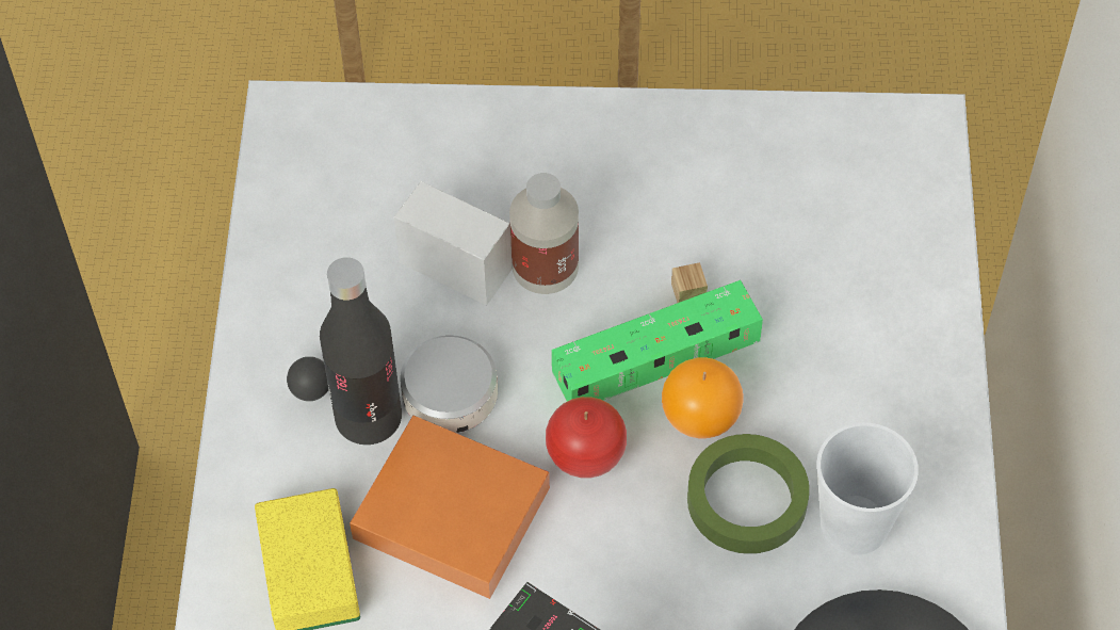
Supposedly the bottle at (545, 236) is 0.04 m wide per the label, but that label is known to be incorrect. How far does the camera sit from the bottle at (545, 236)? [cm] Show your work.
True size ≈ 6.0 cm
Opposite edges: (510, 233), (578, 233)
Apparent size = 578 − 510 = 68 px
Focal length ≈ 2270 px
Distance from the camera = focal length × true size / apparent size = 2270 × 6.0 / 68 = 200.3 cm
